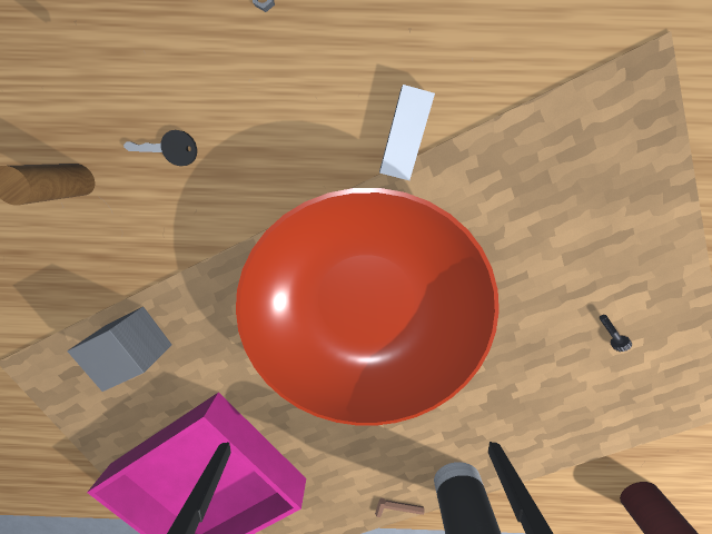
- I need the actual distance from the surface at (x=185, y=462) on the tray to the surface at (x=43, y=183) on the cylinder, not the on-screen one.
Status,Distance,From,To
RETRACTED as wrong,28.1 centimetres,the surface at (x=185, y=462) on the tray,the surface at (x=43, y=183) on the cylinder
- 28.4 centimetres
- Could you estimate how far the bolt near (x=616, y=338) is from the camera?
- 28.4 centimetres
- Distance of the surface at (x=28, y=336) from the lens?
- 30.7 centimetres
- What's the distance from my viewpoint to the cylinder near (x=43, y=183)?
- 22 centimetres
